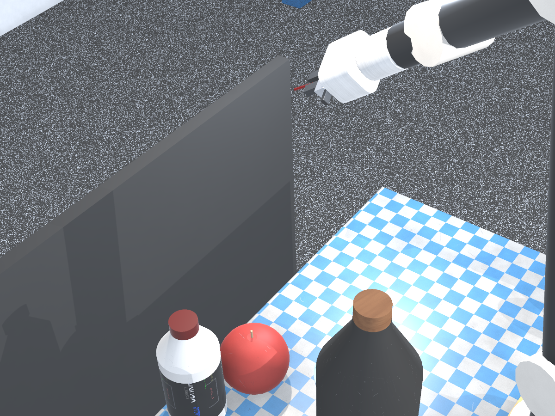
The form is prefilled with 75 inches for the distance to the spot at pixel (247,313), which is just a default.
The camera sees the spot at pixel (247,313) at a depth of 55.5 inches.
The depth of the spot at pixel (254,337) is 36.4 inches.
